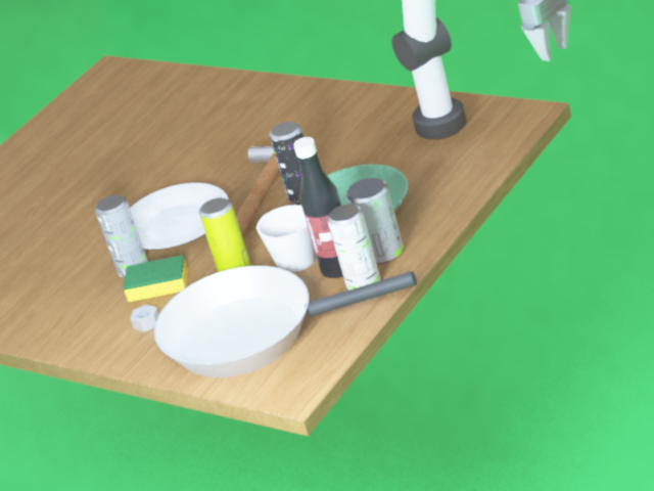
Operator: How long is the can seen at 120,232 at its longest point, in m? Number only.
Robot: 0.12
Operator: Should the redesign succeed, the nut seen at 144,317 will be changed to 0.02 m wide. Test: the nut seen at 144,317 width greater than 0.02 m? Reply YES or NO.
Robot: YES
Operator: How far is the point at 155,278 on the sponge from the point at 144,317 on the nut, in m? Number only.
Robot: 0.09
